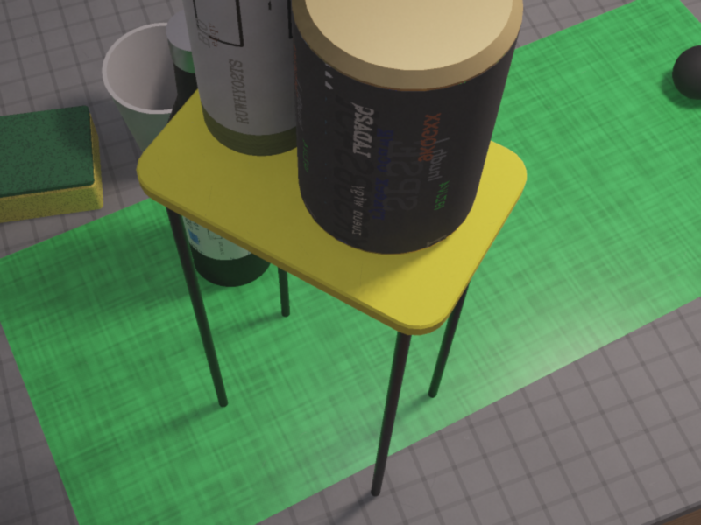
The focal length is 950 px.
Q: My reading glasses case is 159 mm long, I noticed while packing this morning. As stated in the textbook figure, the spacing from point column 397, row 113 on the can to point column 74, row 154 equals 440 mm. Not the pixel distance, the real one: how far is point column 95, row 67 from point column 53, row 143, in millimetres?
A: about 110 mm
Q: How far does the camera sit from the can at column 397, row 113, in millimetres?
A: about 295 mm
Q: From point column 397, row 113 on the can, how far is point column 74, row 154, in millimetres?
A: 440 mm
